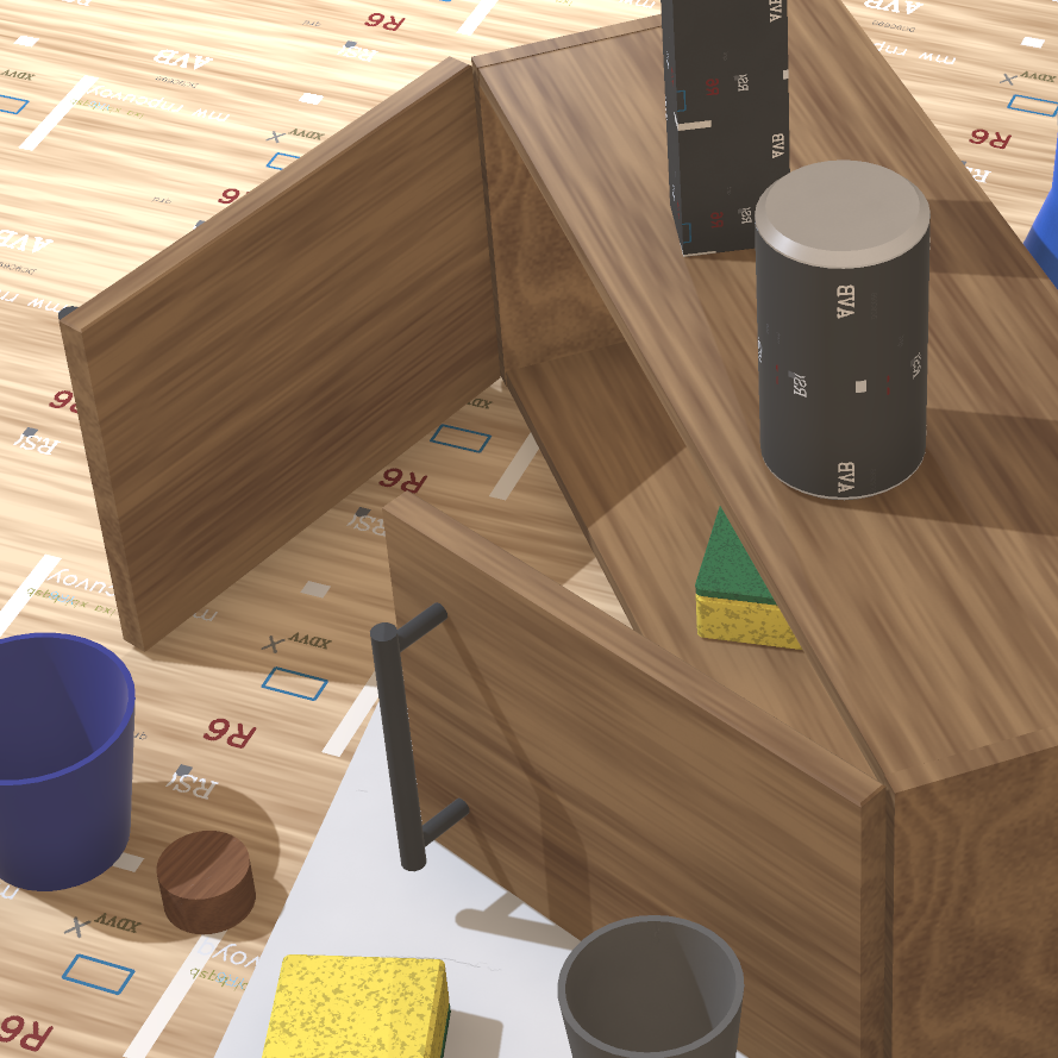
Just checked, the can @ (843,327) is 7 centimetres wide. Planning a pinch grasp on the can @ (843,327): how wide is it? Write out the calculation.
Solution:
Actual size = 7.0 cm (from the question)
No estimate is needed, so the answer is 7.0 cm.
